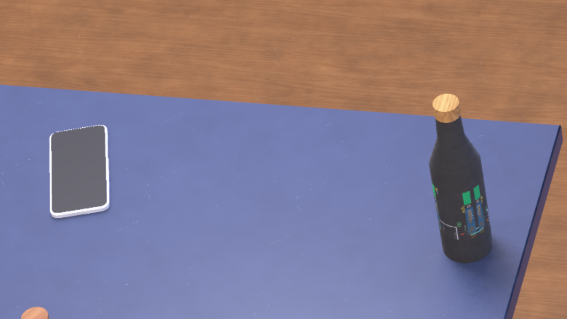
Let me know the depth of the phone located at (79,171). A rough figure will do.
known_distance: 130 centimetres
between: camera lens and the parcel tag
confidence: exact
It's roughly 346 centimetres from the lens.
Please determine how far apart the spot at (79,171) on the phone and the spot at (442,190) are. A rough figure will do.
Estimated: 52 centimetres.
